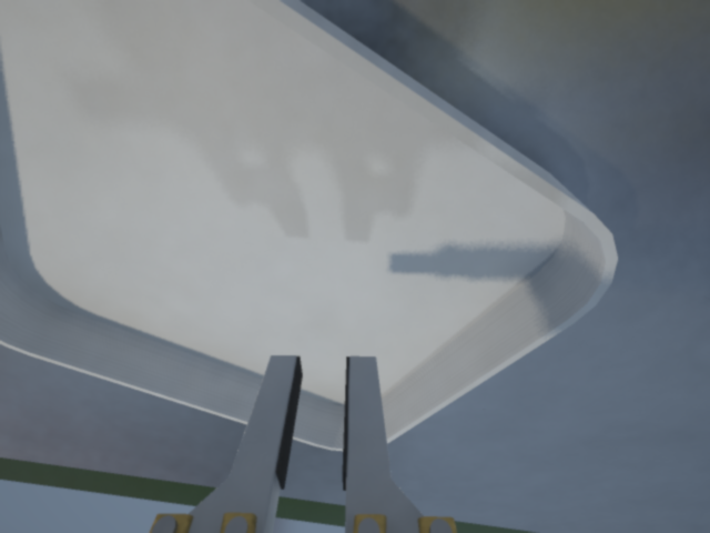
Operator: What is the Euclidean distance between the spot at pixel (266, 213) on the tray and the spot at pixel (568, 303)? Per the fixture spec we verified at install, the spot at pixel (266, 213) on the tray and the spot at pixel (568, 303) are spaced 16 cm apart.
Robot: 16 cm
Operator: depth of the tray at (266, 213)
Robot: 17.1 cm
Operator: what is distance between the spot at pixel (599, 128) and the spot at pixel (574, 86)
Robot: 2.3 cm
